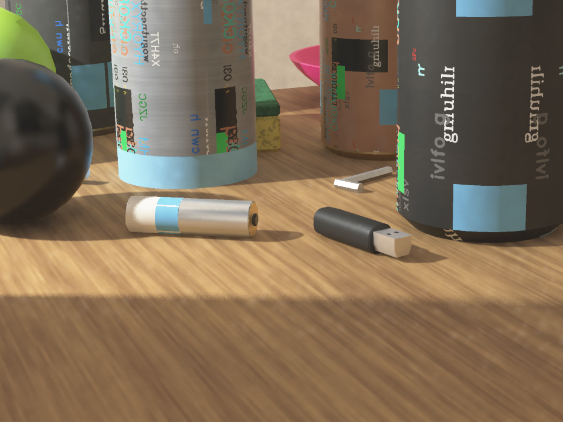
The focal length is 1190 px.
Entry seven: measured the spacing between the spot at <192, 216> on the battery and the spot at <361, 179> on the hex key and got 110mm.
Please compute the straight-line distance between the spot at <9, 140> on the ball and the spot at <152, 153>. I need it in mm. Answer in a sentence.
A straight line from the spot at <9, 140> on the ball to the spot at <152, 153> would be 99mm long.

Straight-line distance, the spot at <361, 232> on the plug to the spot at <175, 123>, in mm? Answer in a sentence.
From the spot at <361, 232> on the plug to the spot at <175, 123> it is 132mm.

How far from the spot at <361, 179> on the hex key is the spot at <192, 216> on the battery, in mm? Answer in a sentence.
The Euclidean distance from the spot at <192, 216> on the battery to the spot at <361, 179> on the hex key measures 110mm.

